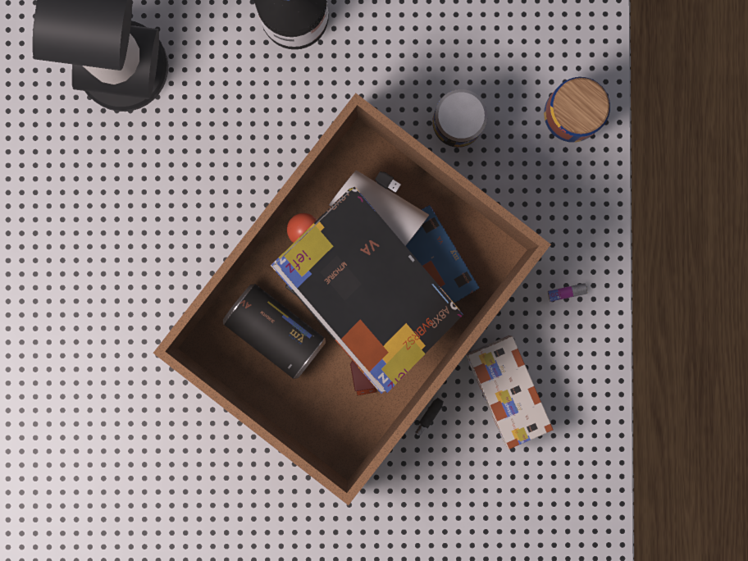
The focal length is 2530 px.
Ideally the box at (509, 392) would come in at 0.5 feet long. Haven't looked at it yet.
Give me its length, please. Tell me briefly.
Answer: The span of the box at (509, 392) along its longest direction is 0.4 feet.
